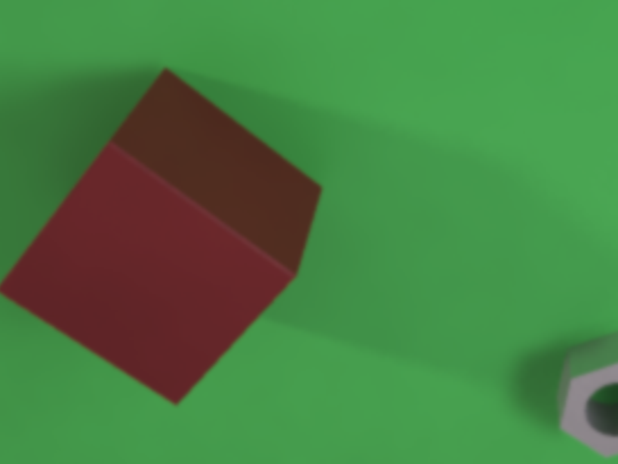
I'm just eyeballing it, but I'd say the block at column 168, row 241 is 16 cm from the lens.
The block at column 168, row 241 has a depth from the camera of 21 cm.
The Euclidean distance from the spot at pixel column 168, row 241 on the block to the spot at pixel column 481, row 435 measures 11 cm.
